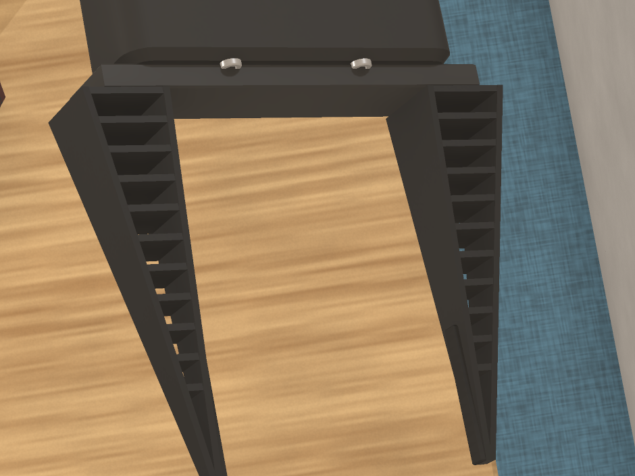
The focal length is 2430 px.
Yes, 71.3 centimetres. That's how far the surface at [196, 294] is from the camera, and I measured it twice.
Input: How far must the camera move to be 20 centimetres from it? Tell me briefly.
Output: Going by the figure you gave, it's 51.3 centimetres.
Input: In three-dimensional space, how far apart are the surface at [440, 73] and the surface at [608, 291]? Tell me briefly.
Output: The 3D distance between the surface at [440, 73] and the surface at [608, 291] comes to 130.4 centimetres.
